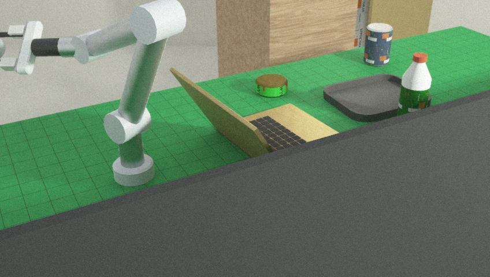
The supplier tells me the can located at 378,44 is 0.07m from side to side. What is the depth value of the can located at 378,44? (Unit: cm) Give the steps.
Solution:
Real span = 7.0 cm (as stated)
Endpoints: (365, 43), (390, 46)
Span in pixels = √((390 − 365)² + (46 − 43)²) = 25 px
Focal length ≈ 560 px
Depth = focal length × real span / span in pixels = 560 × 7.0 / 25 = 156.8 cm
